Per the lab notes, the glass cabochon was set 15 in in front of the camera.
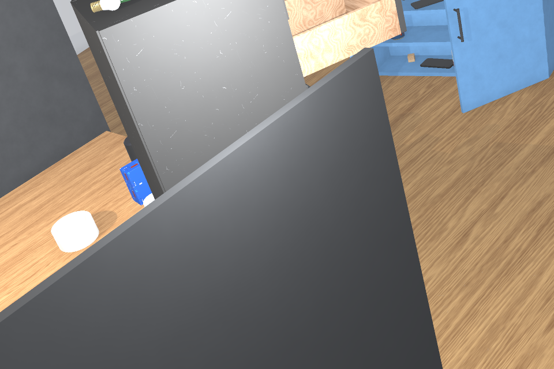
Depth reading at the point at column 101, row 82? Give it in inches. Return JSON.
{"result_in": 179.7}
